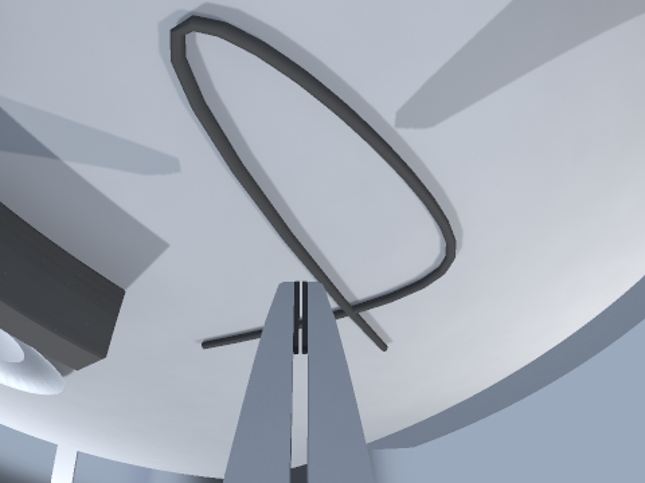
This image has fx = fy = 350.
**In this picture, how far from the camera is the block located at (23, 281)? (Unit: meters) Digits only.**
0.129

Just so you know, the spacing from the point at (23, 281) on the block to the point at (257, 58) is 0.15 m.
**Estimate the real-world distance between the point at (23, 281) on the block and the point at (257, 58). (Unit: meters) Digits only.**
0.15

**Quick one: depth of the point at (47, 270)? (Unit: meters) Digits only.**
0.141

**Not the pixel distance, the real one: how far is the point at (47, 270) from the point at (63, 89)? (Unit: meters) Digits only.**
0.097

